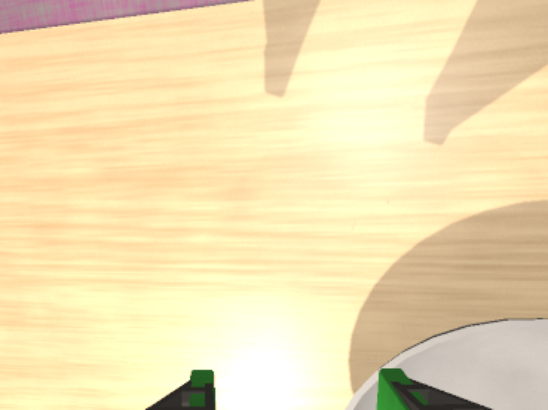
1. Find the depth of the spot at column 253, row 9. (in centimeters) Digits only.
21.1
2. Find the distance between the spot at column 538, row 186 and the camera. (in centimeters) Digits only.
22.2
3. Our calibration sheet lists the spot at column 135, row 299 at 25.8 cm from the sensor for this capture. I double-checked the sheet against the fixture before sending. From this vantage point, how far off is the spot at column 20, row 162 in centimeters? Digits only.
24.1
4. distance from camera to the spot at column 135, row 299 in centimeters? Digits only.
25.8
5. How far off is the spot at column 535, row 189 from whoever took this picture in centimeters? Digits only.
22.1
